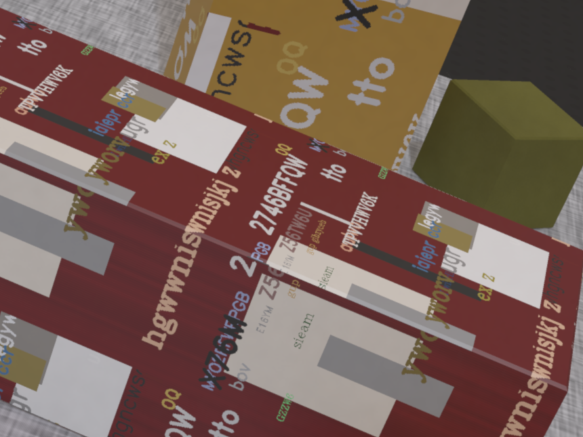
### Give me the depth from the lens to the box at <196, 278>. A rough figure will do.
Looks like 40 cm.

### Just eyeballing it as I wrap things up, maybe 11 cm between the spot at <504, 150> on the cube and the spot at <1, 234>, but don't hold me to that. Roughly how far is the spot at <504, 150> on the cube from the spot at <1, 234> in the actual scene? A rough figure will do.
About 24 cm, straight-line.

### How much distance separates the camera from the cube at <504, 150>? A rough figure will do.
The depth is 59 cm.

